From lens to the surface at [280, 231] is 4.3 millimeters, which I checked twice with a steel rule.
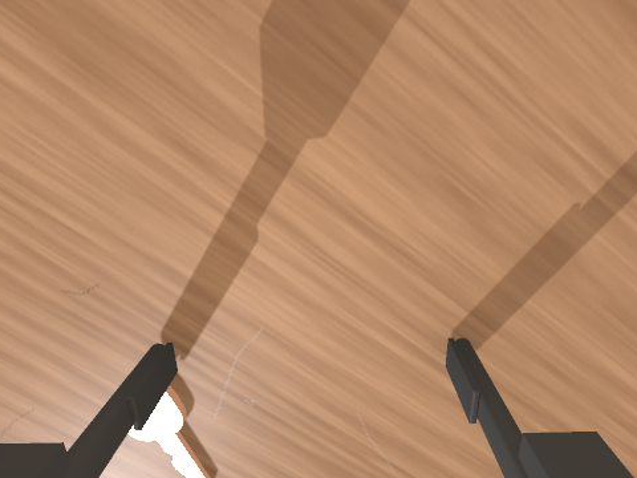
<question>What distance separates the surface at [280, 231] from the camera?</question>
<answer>That 4.3 millimeters doesn't fit this picture. I'd estimate 110 millimeters.</answer>
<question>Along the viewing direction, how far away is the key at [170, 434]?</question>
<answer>132 millimeters.</answer>
